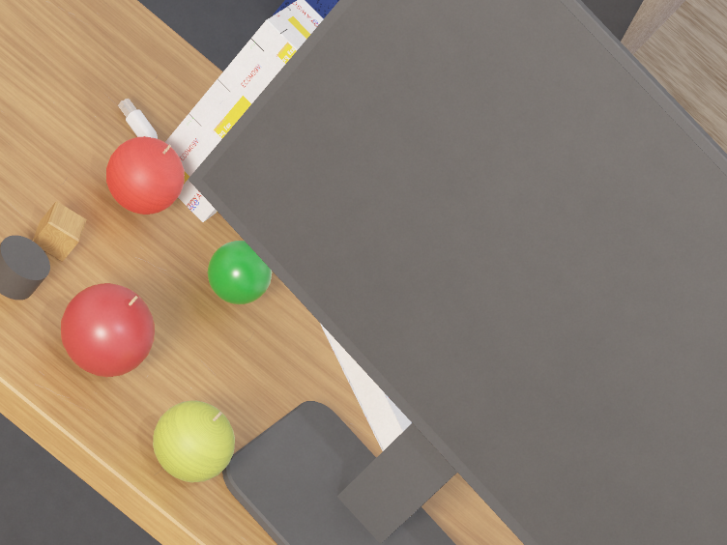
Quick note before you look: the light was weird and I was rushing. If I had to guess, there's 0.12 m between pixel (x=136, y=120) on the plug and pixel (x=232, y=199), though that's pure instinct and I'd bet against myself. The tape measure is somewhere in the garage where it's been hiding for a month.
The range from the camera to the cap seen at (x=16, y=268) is 2.11 m.
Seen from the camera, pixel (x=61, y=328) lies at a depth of 2.11 m.
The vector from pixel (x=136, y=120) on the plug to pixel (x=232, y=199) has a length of 0.26 m.
